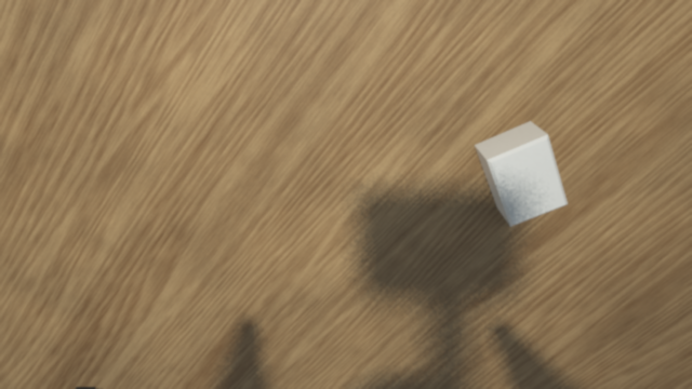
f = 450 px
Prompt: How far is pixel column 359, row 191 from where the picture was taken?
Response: 20 cm

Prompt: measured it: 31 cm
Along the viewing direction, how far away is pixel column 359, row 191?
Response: 31 cm

